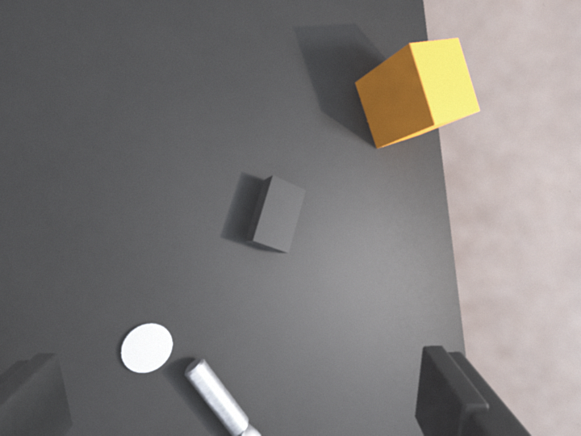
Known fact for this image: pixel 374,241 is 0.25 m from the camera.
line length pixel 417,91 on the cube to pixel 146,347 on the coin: 0.228 m
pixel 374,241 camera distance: 0.25 m
